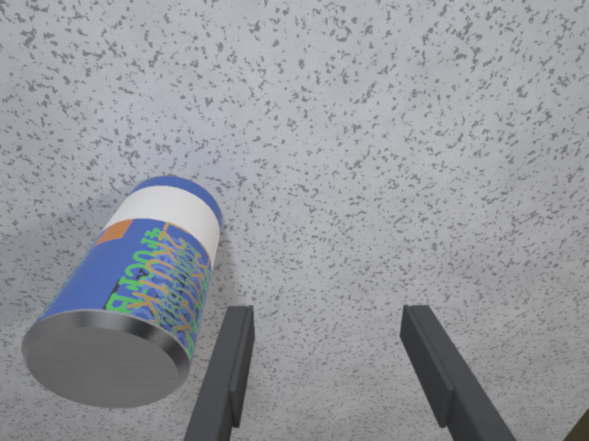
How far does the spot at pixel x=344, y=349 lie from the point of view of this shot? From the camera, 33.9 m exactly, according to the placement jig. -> 33.9 m can't be right. It looks like about 33.9cm.
